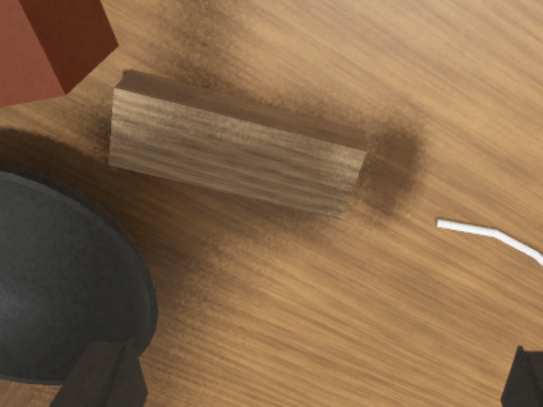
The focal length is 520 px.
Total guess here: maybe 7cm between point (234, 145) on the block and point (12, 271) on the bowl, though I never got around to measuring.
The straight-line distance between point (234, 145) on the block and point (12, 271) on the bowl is 12cm.
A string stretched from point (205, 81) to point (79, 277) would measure 10.6cm.
